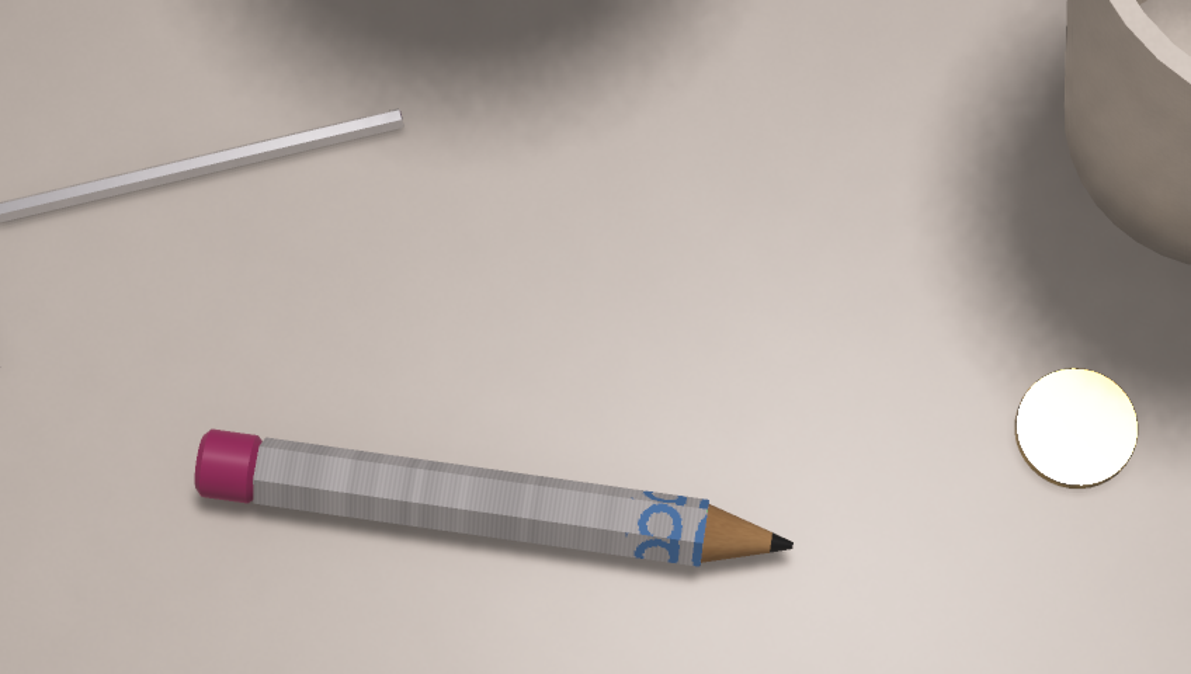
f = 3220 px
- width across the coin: 19mm.
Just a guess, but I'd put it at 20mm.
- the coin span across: 19mm.
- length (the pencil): 91mm.
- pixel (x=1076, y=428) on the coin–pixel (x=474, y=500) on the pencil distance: 94mm.
